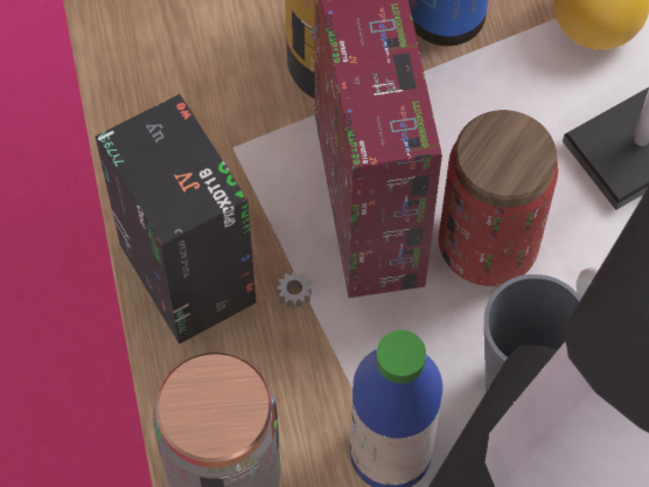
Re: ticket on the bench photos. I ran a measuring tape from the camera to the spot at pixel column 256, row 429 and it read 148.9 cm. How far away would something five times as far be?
744.5 cm.

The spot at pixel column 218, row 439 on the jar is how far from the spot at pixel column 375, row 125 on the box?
29.5 cm.

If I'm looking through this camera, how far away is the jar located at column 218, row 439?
148.5 cm.

